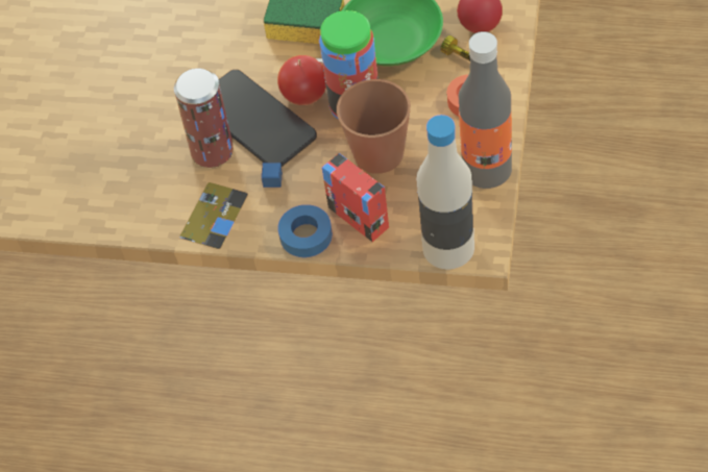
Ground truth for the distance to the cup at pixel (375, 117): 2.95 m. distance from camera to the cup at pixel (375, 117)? 2.95 m
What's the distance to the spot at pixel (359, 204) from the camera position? 2.8 m
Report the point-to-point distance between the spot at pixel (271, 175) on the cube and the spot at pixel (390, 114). 0.22 m
